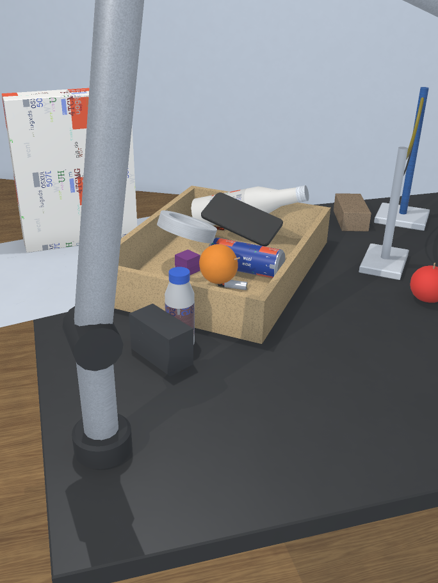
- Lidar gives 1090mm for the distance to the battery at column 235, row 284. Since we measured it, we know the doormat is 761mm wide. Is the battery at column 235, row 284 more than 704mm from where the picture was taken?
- Yes
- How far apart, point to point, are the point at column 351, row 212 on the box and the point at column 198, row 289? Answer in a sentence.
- A straight line from the point at column 351, row 212 on the box to the point at column 198, row 289 would be 495mm long.
